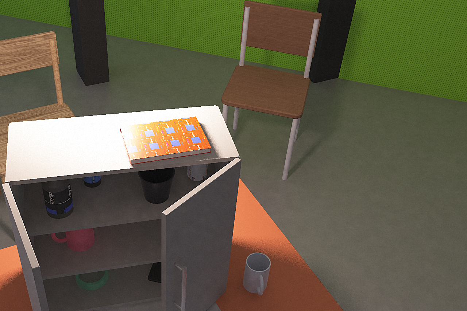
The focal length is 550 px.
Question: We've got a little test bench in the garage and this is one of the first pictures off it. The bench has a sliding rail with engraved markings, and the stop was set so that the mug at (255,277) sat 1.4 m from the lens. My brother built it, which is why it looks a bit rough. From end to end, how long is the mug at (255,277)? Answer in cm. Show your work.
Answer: Depth = 140.0 cm, as given
Edge pixels: (252, 293), (260, 253)
Apparent size = √((260 − 252)² + (293 − 253)²) = 41 px
Physical size = depth × apparent size / focal length = 140.0 × 41 / 550 = 10.4 cm
